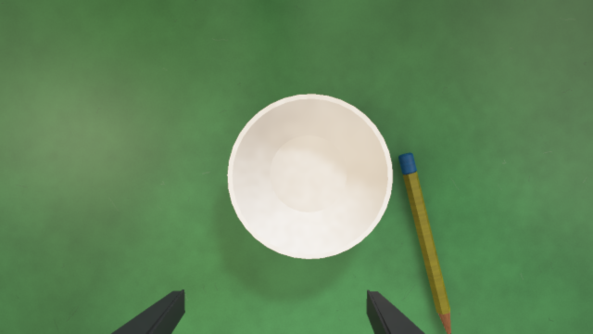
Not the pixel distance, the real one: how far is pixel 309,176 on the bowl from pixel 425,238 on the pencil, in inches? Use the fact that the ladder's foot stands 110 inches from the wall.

3.8 inches

